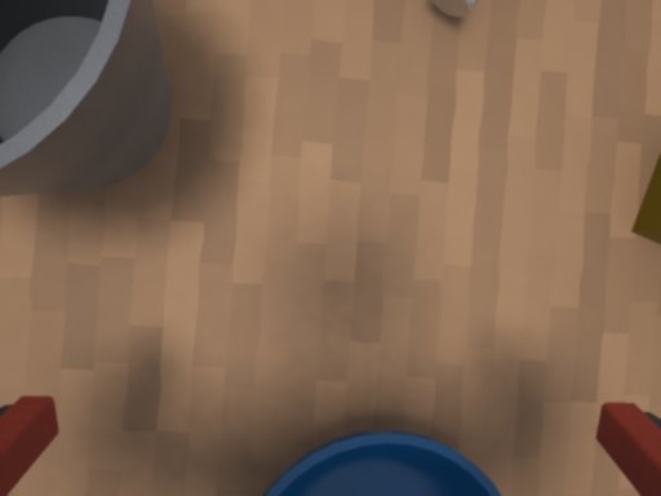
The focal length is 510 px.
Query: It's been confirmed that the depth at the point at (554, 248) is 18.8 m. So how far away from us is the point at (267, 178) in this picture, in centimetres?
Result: Approximately 17.5 centimeters.
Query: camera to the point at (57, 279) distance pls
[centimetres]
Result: Approximately 16.7 centimeters.
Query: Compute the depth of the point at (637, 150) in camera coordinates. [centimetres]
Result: Approximately 19.2 centimeters.
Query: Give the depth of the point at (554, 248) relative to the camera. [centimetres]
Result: It looks closer to 18.8 centimeters, so I'd double-check that 18.8 m.
